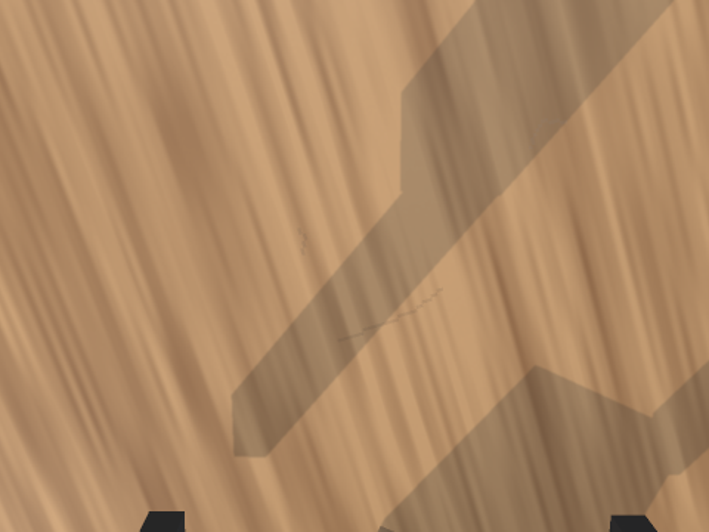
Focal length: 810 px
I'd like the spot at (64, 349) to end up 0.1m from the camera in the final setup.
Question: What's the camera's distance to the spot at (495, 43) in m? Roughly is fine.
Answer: 0.13m

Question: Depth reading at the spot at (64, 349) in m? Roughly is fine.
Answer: 0.14m

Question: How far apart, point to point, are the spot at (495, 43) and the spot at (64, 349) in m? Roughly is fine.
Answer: 0.09m

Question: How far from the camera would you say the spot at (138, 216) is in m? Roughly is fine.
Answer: 0.13m

